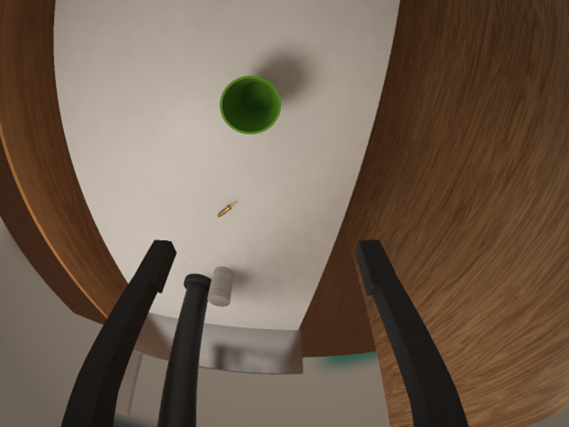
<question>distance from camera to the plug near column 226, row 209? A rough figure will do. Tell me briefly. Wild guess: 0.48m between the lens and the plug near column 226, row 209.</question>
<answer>0.42m from the camera.</answer>
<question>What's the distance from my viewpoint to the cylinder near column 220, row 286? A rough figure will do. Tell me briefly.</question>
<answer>The camera is 0.49m from the cylinder near column 220, row 286.</answer>
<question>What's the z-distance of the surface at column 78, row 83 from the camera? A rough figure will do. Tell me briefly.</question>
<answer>That's 0.24m.</answer>
